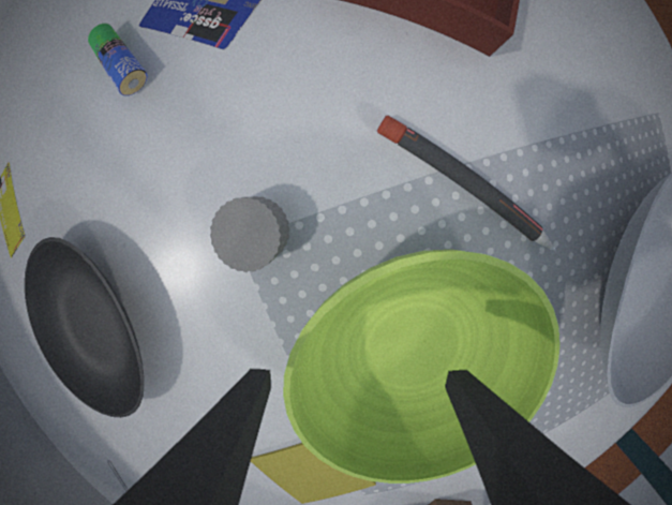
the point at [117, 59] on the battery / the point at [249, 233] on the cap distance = 14.4 cm
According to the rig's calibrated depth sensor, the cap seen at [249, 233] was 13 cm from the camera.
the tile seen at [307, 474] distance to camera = 18.3 cm
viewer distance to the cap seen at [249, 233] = 13 cm
